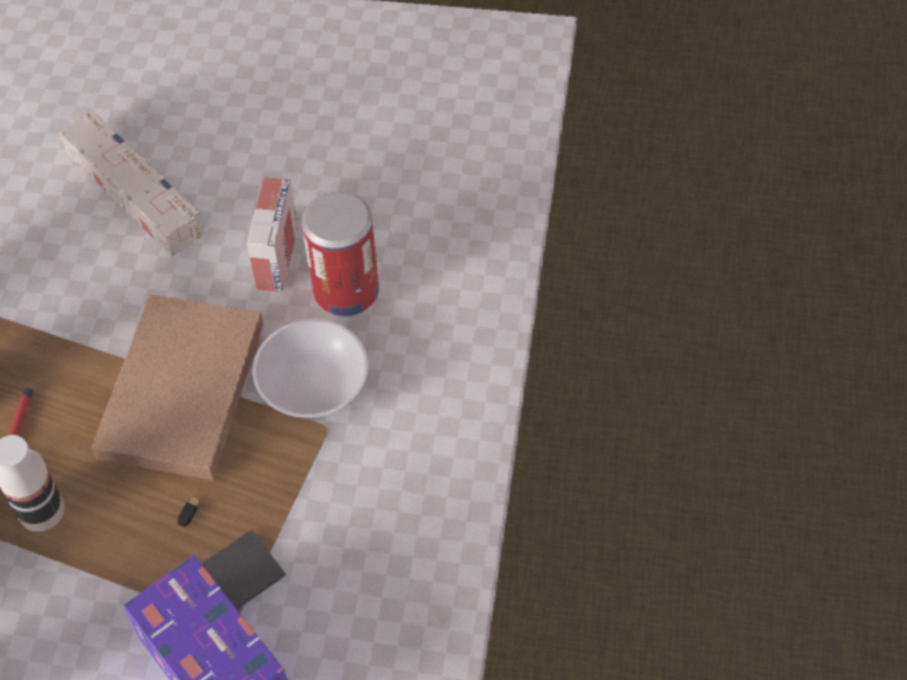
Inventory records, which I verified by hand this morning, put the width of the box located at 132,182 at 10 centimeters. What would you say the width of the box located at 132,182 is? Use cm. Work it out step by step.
Physical span = 10.0 cm (from the question)
No estimate is needed, so the answer is 10.0 cm.
